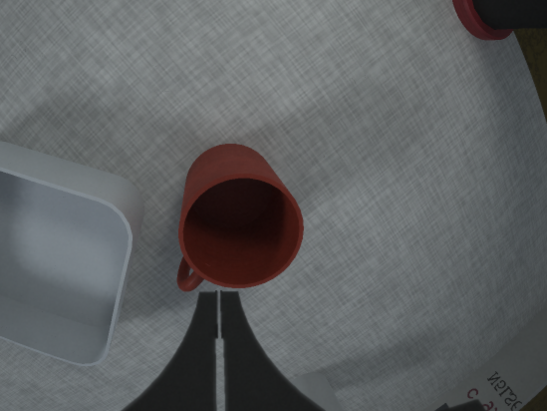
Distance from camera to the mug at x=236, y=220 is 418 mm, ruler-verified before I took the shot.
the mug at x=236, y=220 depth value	418 mm
